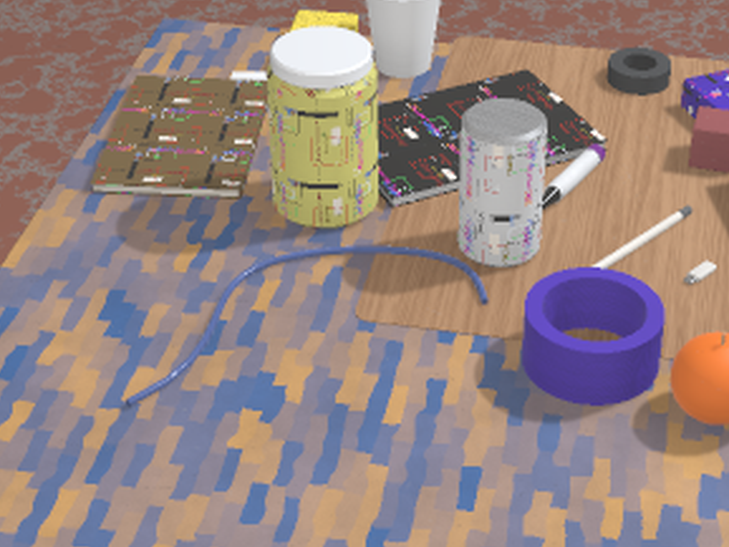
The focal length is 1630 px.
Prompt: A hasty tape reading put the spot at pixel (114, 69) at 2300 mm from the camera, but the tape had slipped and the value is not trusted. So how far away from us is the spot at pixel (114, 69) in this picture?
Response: Estimated at 3353 mm.

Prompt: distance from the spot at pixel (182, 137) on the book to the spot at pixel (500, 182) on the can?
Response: Roughly 335 mm.

